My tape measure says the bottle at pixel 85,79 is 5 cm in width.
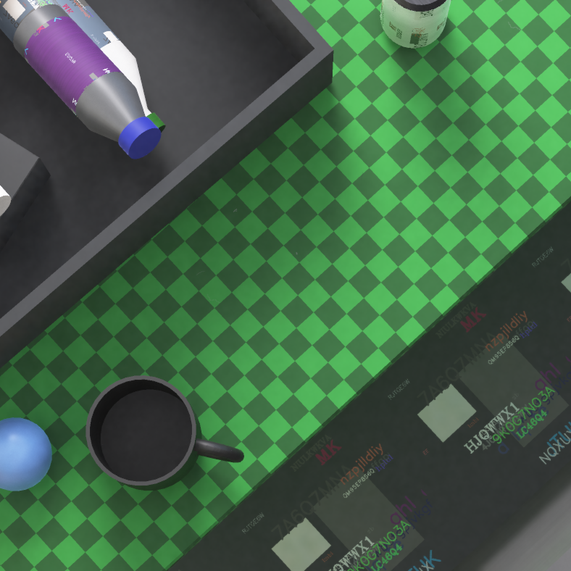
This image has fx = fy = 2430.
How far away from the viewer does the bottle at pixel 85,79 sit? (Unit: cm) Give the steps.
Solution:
Real span = 5.0 cm, as given
Edge pixels: (66, 104), (112, 62)
Apparent span = √((112 - 66)² + (104 - 62)²) = 62 px
Distance = focal length · real span / apparent span = 2430 · 5.0 / 62 = 196.0 cm
